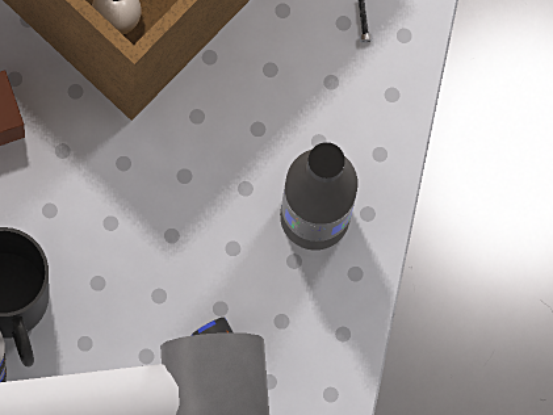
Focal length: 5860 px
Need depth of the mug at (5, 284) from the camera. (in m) About 5 meters
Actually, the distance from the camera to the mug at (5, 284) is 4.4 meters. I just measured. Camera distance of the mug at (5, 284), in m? 4.4 meters
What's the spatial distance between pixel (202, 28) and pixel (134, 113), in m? About 0.1 meters
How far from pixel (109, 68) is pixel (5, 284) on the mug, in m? About 0.2 meters
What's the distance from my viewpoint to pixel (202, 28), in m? About 4.4 meters
